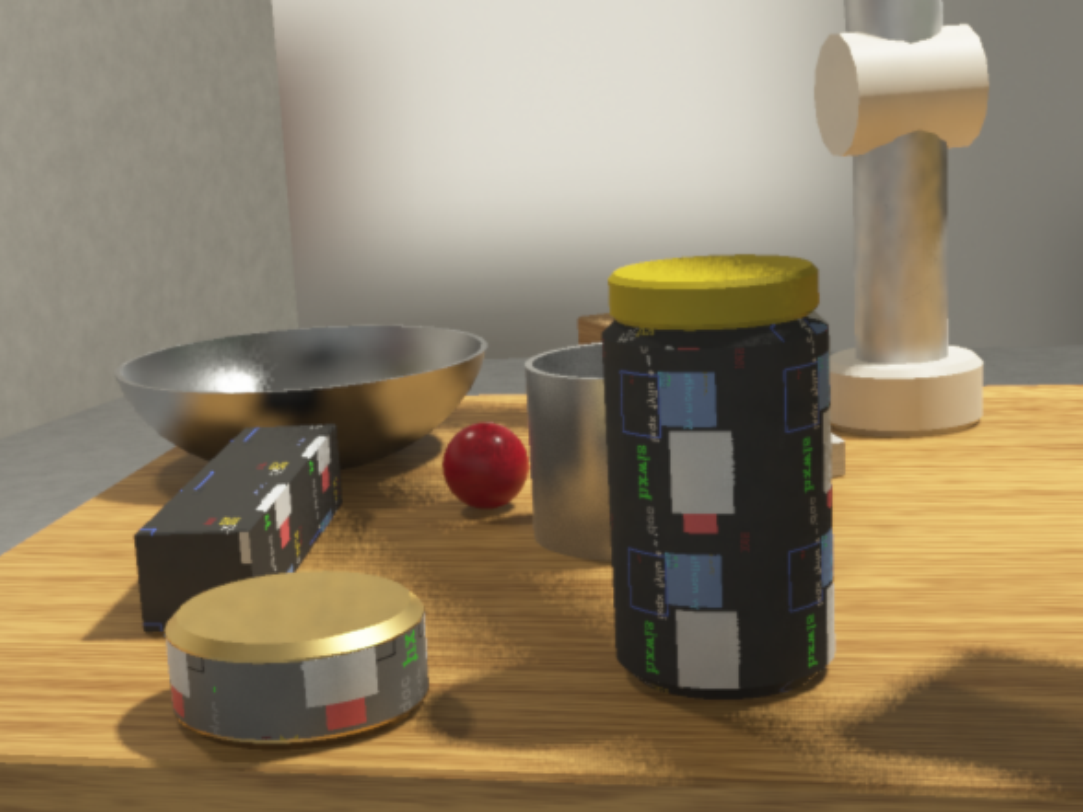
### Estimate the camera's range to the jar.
569 millimeters

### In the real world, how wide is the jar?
70 millimeters

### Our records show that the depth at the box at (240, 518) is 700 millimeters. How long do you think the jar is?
141 millimeters

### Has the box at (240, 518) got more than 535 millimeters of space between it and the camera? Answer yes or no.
yes

